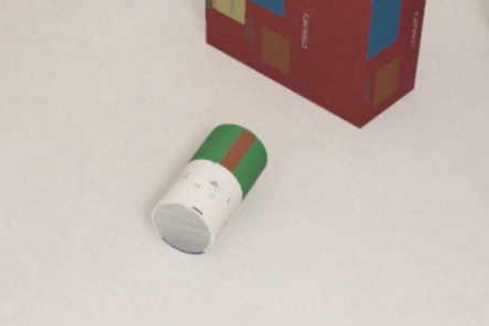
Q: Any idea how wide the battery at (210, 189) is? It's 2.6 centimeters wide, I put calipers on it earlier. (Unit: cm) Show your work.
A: True span: about 2.6 cm, as given
There's nothing to calculate: the width is 2.6 cm.
